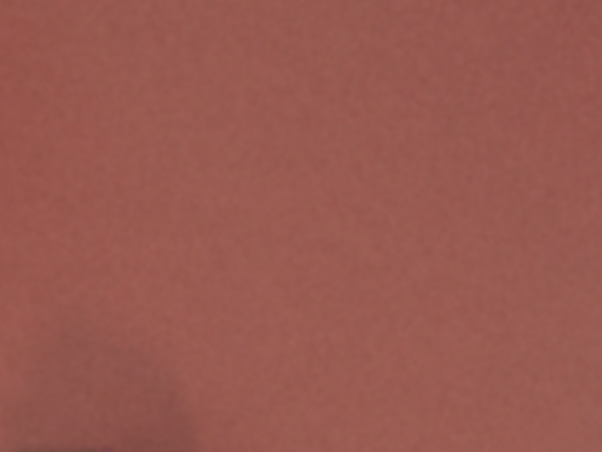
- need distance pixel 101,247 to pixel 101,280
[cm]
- 0.9 centimetres
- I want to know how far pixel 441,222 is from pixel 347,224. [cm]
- 2.4 centimetres
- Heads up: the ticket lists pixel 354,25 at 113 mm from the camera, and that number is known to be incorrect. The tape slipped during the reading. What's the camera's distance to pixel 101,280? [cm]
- 25.8 centimetres
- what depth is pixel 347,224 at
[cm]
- 27 centimetres
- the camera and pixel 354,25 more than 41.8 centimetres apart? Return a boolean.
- false
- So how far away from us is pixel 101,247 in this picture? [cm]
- 26 centimetres
